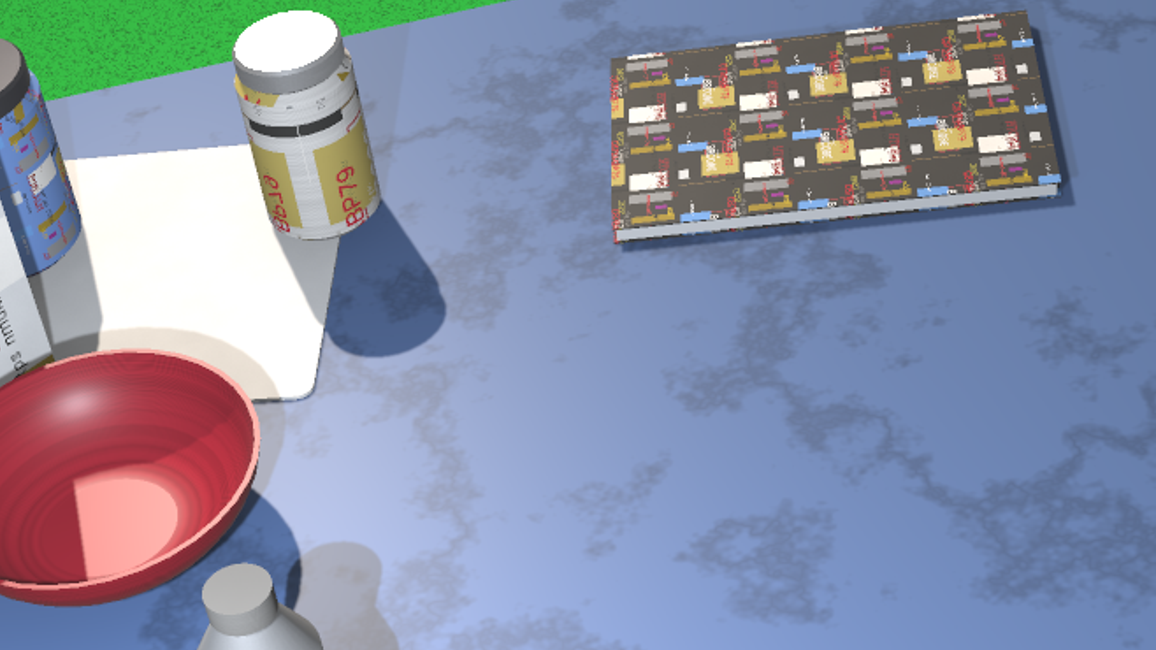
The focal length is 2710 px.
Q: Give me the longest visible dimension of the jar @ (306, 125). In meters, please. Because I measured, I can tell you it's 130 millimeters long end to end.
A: 0.13 m
